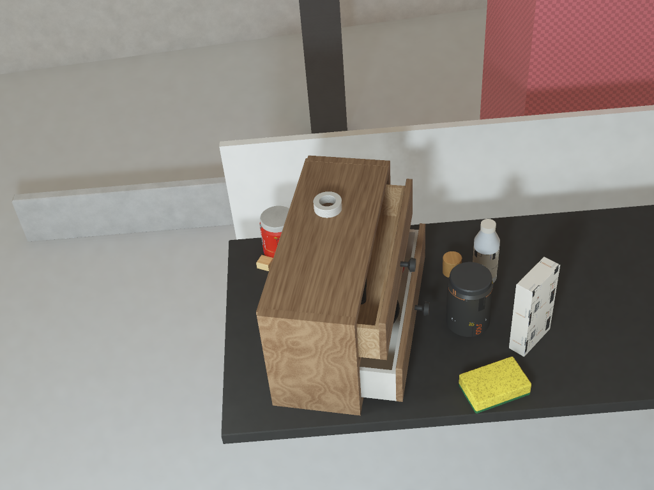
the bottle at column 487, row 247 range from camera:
6 feet.
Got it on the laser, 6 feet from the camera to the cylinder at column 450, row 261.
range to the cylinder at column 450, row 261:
6 feet.
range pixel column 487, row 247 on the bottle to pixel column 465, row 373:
1 foot.
